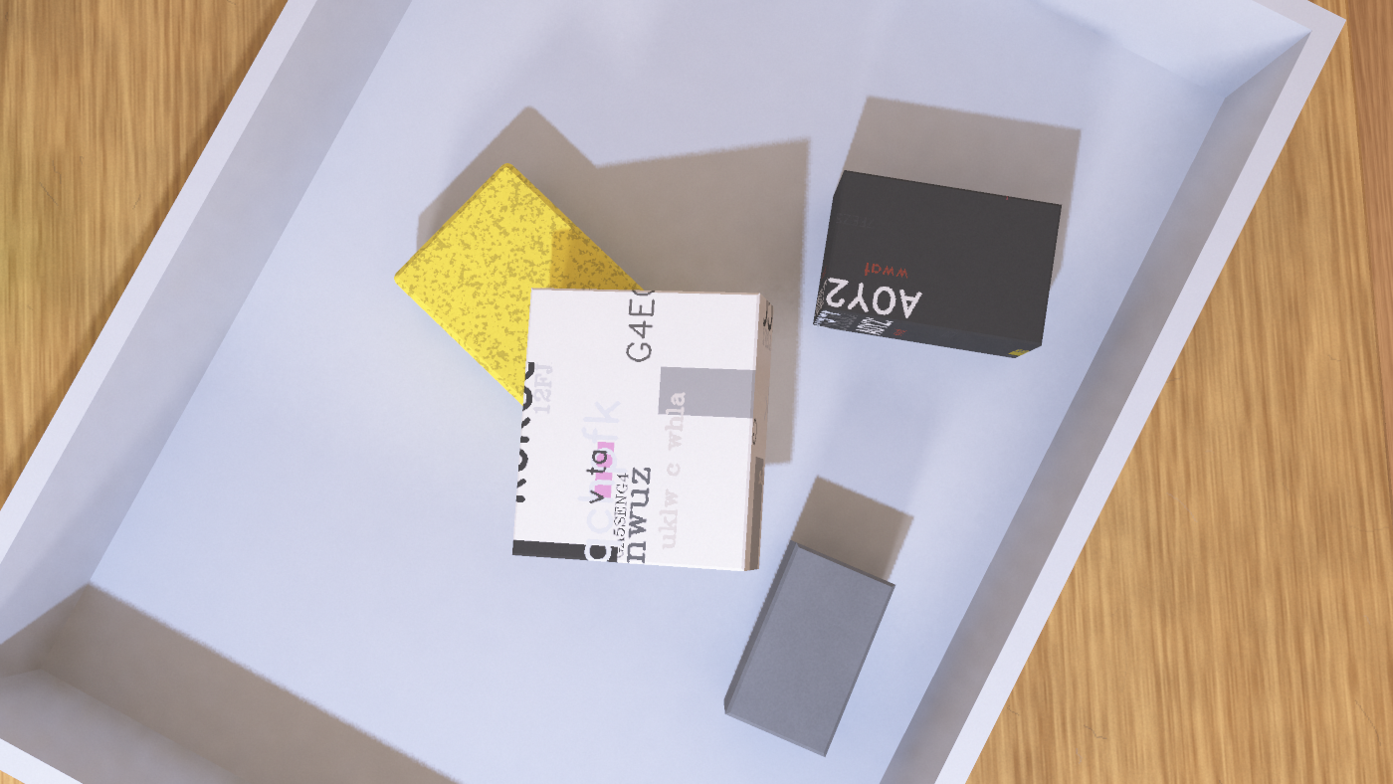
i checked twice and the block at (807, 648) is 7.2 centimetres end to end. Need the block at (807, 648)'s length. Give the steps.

Real size: about 7.2 cm (from the question)
Answer: 7.2 cm
